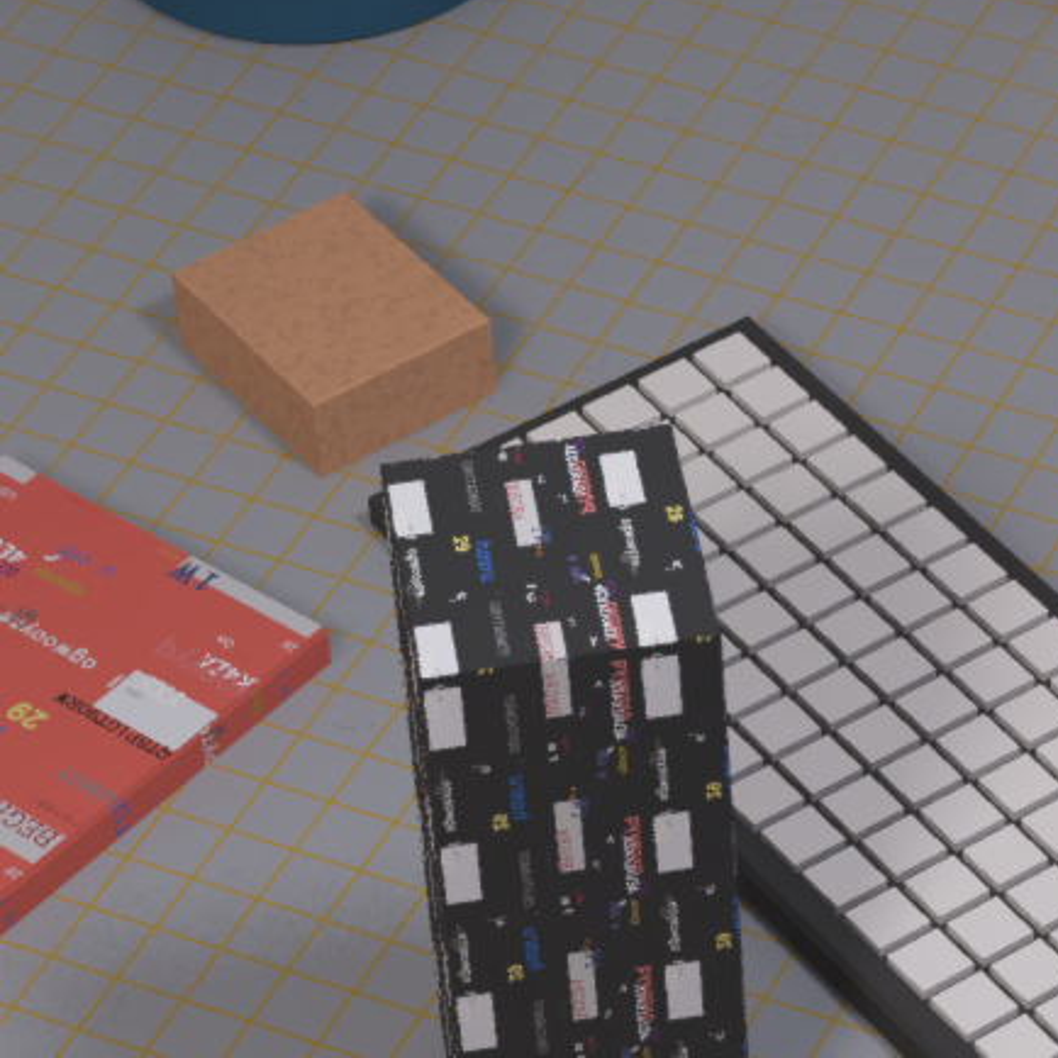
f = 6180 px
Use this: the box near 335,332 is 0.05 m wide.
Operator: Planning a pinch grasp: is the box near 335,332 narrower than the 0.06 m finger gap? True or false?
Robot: True.
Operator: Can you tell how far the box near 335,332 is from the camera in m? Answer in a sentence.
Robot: That's 1.28 m.
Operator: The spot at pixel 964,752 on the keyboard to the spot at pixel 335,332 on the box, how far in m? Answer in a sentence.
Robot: I get 0.18 m.
